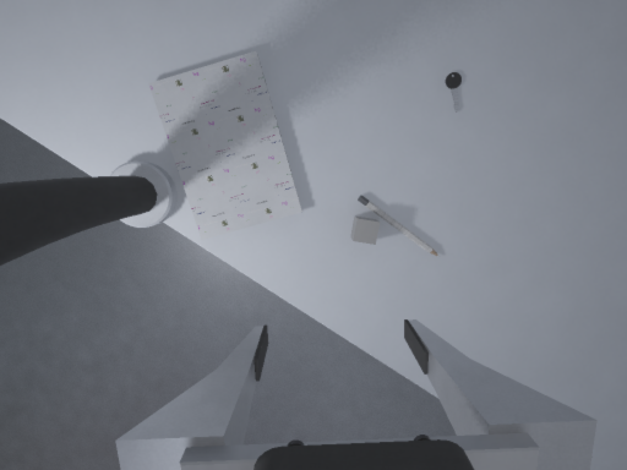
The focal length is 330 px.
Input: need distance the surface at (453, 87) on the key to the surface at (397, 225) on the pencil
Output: around 0.196 meters
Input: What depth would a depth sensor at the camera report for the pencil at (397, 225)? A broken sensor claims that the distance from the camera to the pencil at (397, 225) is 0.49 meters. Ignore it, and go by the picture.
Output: around 0.468 meters
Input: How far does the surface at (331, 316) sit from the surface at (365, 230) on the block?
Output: around 0.145 meters
